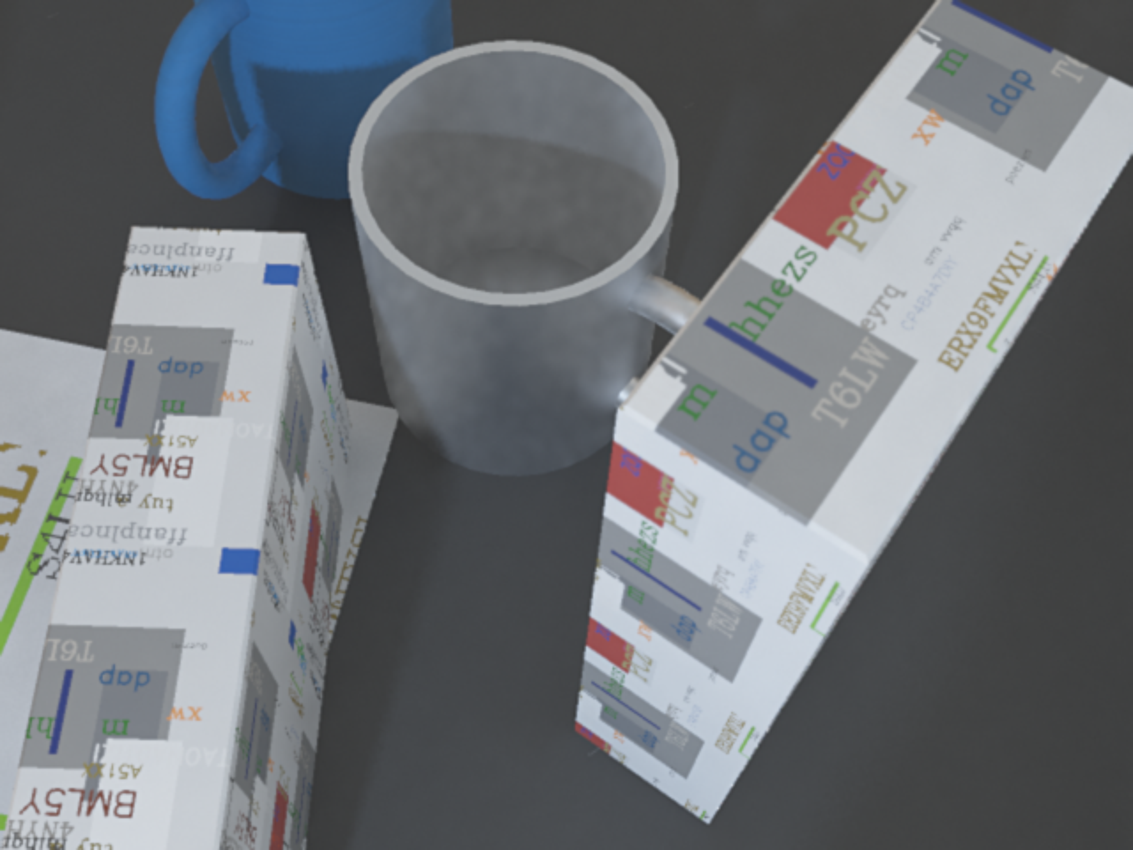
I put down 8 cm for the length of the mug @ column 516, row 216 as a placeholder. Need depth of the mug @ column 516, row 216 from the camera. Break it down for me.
Actual span ≈ 11.4 cm
Edges: (489, 43), (567, 467)
Span in pixels = √((567 − 489)² + (467 − 43)²) = 431 px
Focal length ≈ 1360 px
Depth = focal length × actual span ÷ span in pixels = 1360 × 11.4 ÷ 431 = 36.0 cm
